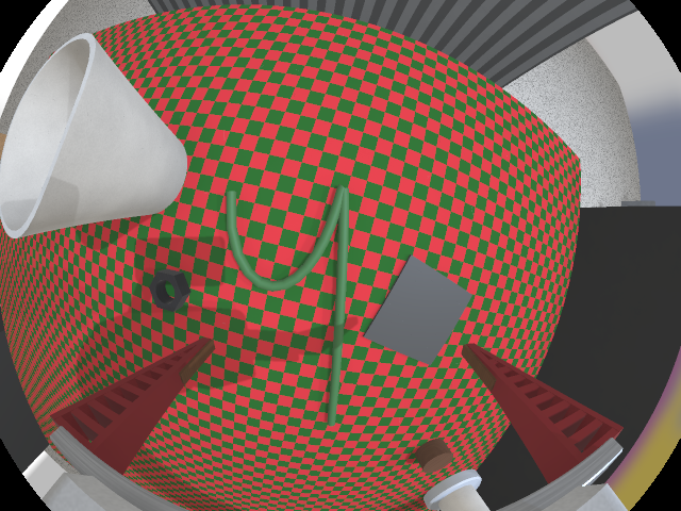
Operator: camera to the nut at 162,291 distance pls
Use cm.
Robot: Around 13.8 cm
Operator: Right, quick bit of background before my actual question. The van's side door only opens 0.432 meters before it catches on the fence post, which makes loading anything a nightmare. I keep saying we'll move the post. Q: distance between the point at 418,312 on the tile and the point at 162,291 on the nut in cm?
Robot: Around 18.8 cm
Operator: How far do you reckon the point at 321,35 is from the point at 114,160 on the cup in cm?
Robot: Around 17.9 cm
